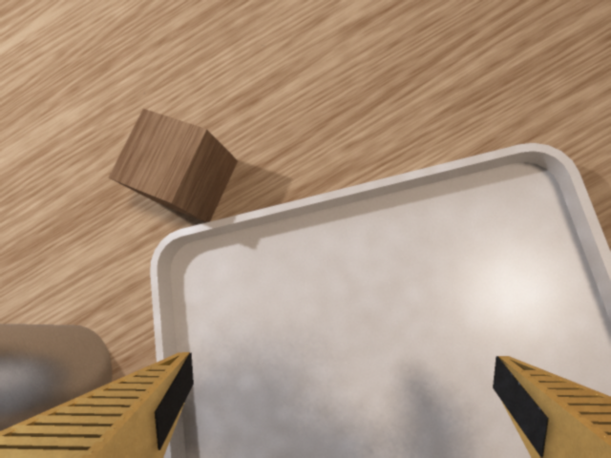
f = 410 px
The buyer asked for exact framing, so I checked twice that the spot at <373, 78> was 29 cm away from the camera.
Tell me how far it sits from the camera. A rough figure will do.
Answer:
29 cm
